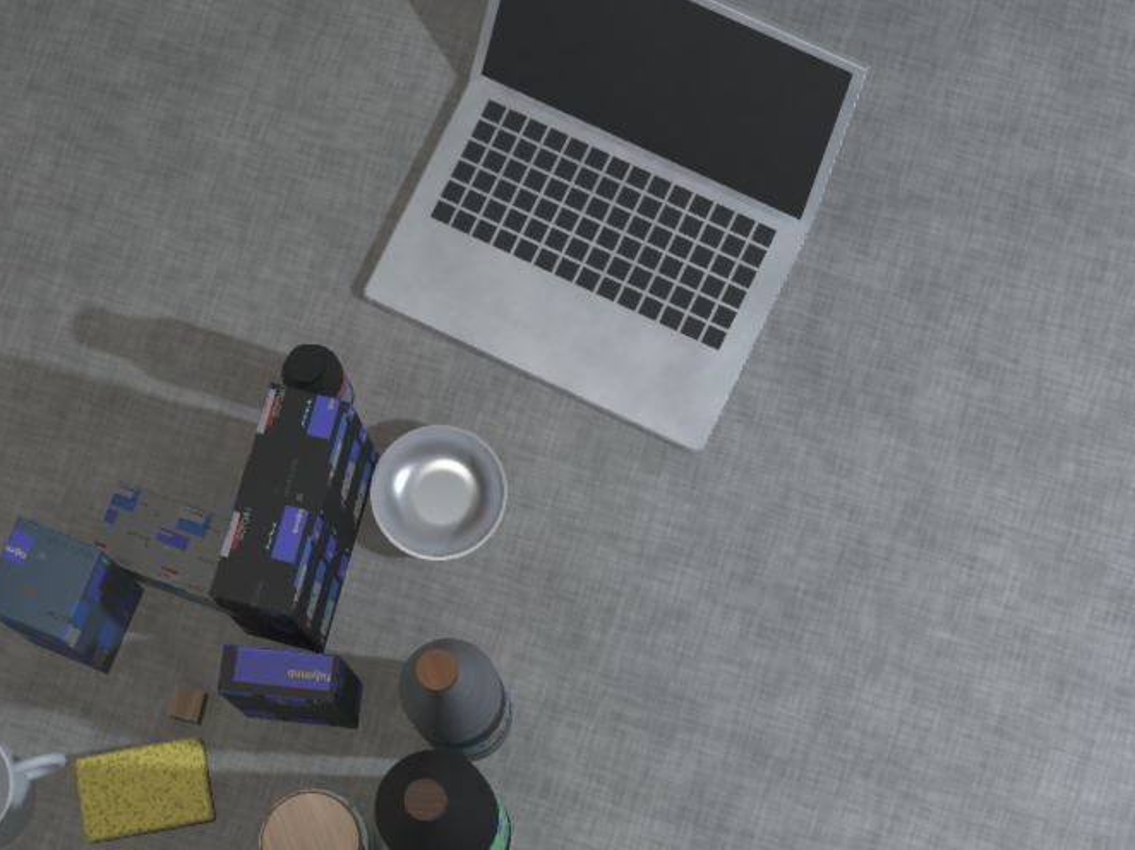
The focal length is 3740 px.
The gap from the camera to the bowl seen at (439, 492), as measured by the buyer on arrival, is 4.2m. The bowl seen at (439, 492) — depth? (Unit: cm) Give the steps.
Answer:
Distance = 420.0 cm (from the question)
There's nothing to calculate: the depth is 420.0 cm.
